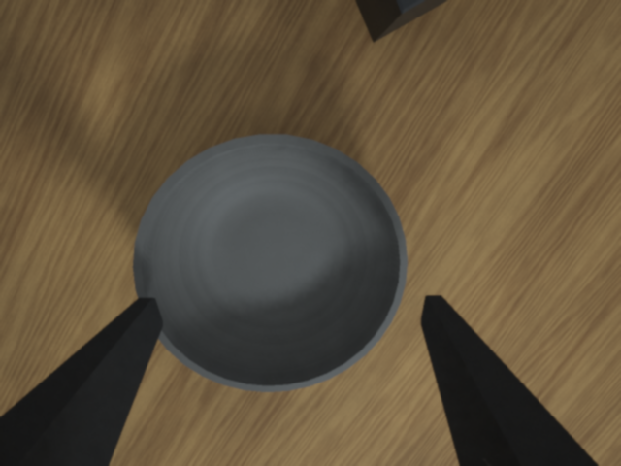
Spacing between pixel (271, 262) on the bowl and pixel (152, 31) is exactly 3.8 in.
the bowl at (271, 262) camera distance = 5.8 in
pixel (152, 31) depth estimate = 5 in
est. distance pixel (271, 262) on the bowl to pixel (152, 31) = 3.8 in
